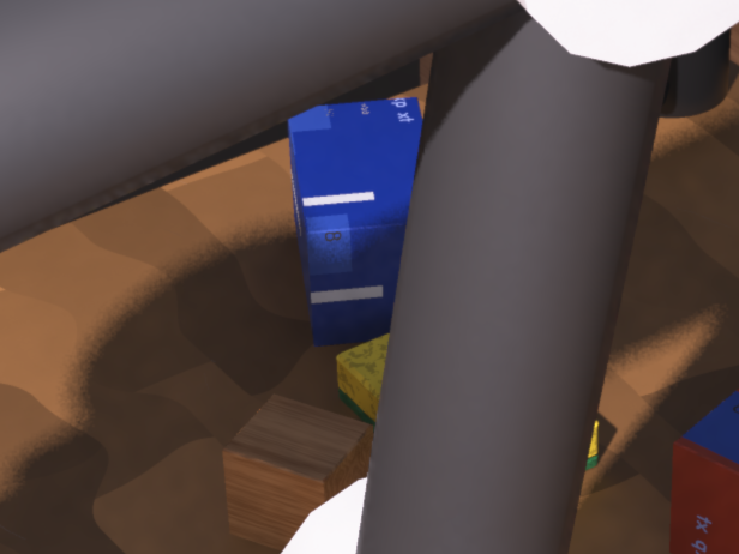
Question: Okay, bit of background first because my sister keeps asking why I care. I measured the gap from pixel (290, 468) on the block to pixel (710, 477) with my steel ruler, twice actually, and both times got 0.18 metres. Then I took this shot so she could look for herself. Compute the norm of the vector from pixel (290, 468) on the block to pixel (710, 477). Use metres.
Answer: 0.18 metres.

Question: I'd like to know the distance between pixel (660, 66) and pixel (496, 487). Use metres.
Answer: Roughly 0.157 metres.

